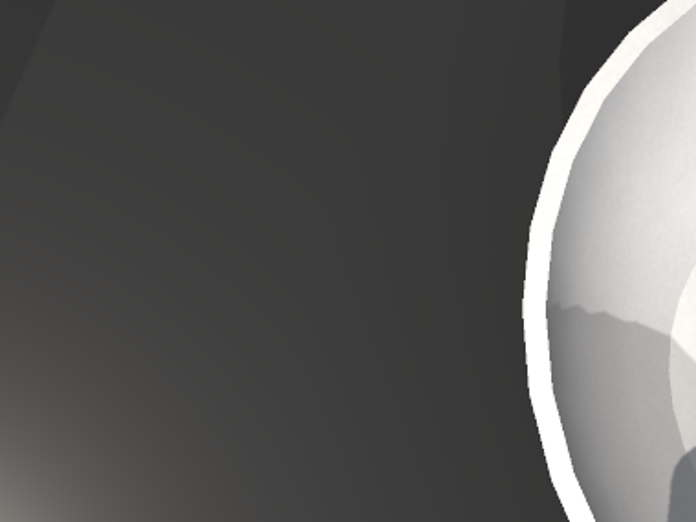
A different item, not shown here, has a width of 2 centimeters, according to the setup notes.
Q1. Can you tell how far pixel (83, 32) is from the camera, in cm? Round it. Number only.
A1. 20

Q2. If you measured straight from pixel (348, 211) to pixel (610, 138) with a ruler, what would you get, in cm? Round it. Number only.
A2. 4

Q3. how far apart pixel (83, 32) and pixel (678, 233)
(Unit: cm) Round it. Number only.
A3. 10

